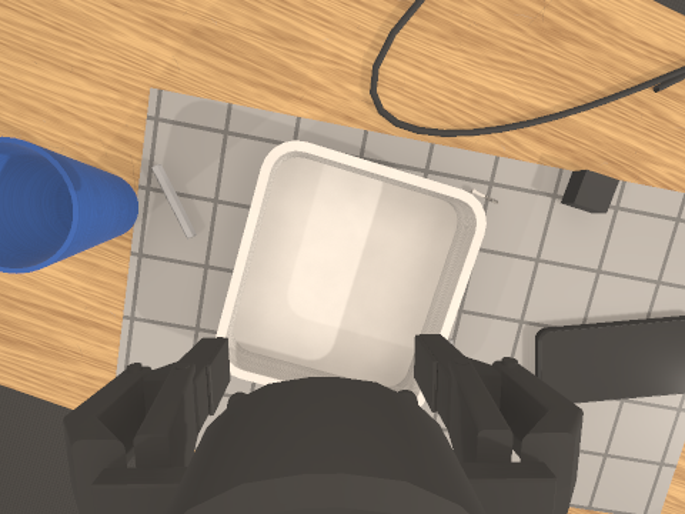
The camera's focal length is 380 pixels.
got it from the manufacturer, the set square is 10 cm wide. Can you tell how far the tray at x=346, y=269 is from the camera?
It's roughly 33 cm from the lens.
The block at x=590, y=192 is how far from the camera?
Estimated at 32 cm.
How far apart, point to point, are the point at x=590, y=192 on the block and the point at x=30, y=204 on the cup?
I get 42 cm.
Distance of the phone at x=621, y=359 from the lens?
The phone at x=621, y=359 sits about 36 cm away.
